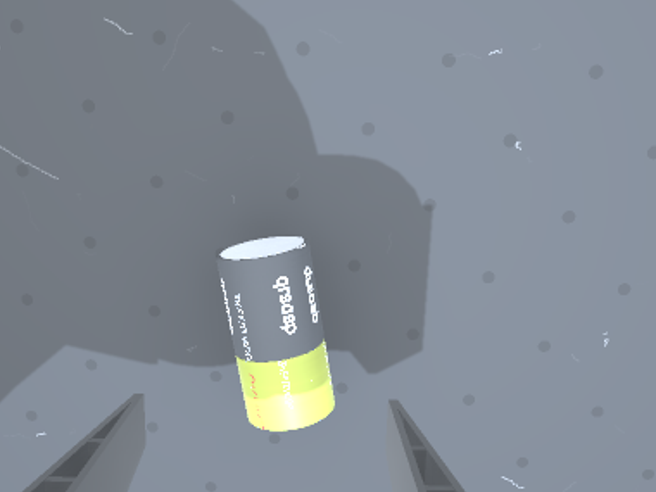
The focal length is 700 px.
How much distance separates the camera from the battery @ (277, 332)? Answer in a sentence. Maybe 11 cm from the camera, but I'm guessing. The depth of the battery @ (277, 332) is 18.5 cm.
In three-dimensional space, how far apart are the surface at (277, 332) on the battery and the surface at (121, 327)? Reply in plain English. Straight-line distance, the surface at (277, 332) on the battery to the surface at (121, 327): 5.7 cm.
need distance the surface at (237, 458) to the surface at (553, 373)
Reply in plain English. Straight-line distance, the surface at (237, 458) to the surface at (553, 373): 10.3 cm.
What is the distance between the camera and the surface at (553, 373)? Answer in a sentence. The surface at (553, 373) sits 21.4 cm from the camera.
